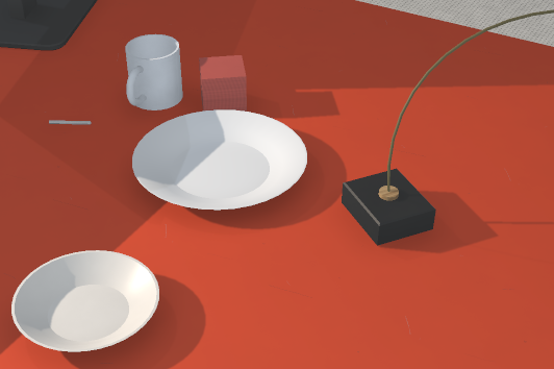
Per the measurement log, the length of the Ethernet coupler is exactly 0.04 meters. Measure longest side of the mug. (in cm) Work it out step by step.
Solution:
Depth: about 126.2 cm
Opposite edges: (152, 34), (154, 109)
Span in pixels = sqrt((154 - 152)^2 + (109 - 34)^2) = 75 px
Focal length: about 890 px
Physical span = depth * span in pixels / focal length = 126.2 * 75 / 890 = 10.6 cm
